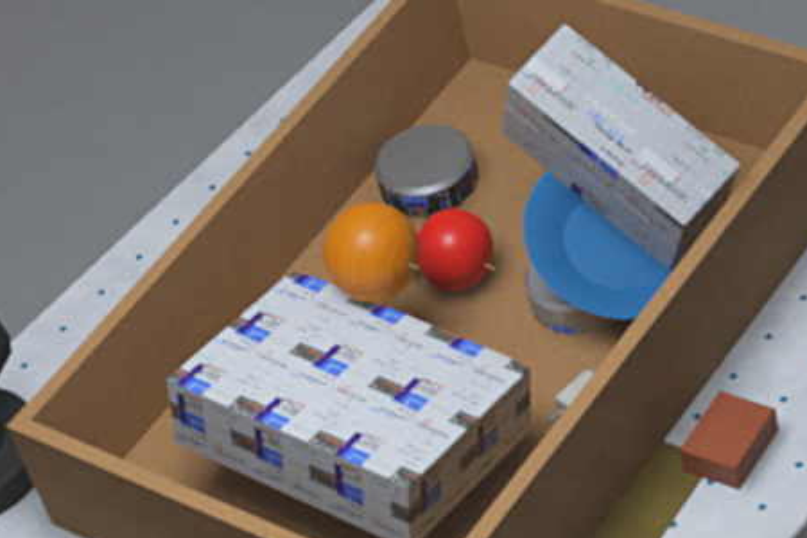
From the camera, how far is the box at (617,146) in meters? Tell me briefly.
Seen from the camera, the box at (617,146) lies at a depth of 2.17 m.
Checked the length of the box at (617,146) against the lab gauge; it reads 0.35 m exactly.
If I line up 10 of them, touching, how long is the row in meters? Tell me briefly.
Going by the figure you gave, it's 3.5 m.
